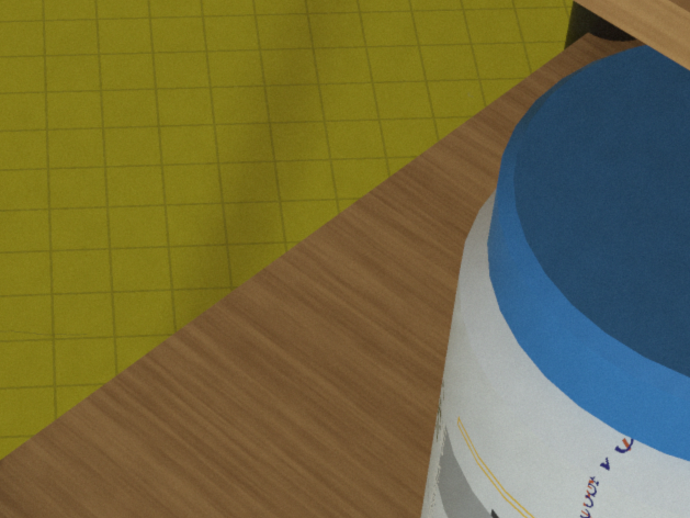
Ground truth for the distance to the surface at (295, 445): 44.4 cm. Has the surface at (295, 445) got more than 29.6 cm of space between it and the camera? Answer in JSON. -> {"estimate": true}
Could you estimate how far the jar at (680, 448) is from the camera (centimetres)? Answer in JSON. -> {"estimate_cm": 27.3}
